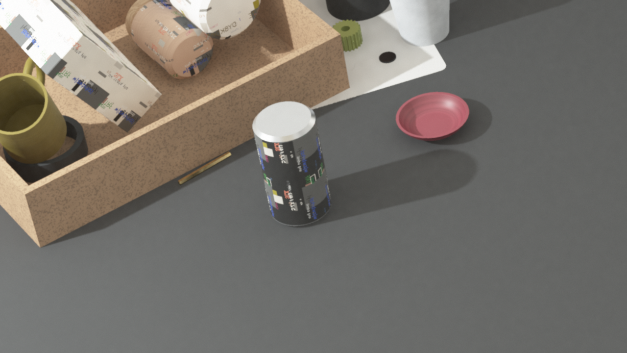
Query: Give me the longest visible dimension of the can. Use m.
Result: 0.13 metres.
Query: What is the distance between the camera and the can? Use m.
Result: 2.58 metres.
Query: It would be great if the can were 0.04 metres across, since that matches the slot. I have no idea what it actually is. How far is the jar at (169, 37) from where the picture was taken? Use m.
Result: 2.83 metres.
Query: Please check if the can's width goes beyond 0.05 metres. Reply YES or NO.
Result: YES.
